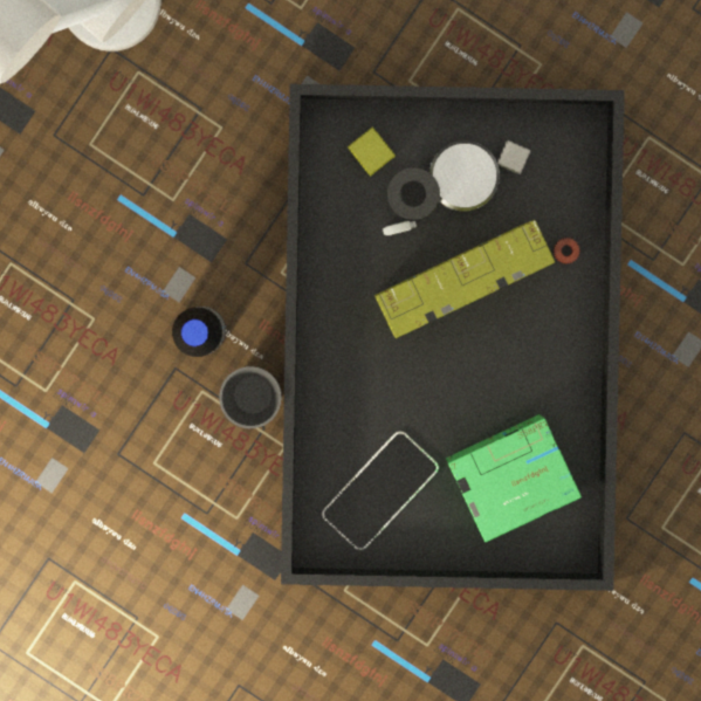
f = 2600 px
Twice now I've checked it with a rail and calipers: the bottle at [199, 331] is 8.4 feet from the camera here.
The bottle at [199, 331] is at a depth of 8.4 feet.
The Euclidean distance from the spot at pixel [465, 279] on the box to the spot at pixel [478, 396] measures 0.6 feet.
